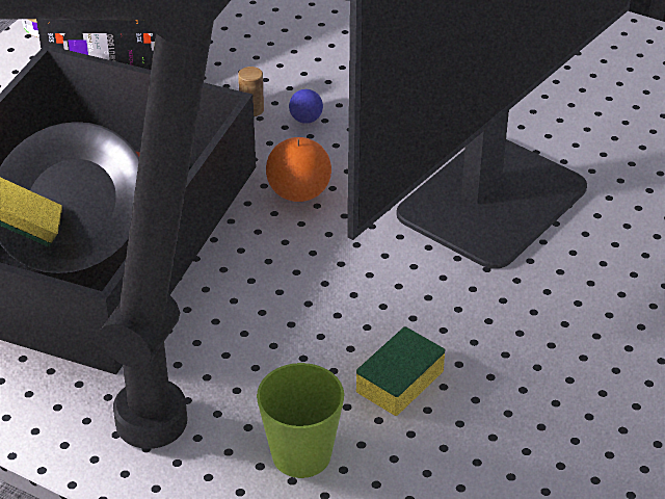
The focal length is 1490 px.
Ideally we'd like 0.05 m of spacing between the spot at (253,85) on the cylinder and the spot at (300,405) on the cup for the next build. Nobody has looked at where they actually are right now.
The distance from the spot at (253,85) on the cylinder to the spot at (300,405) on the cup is 0.57 m.
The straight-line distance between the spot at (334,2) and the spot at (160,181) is 0.97 m.
